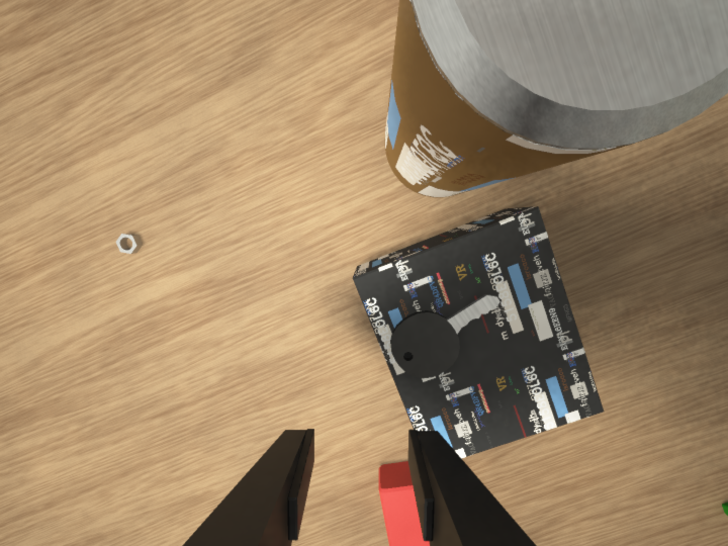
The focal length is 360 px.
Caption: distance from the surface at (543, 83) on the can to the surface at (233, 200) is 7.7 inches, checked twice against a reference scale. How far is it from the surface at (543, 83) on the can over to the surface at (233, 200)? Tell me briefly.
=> 7.7 inches, as you mentioned.
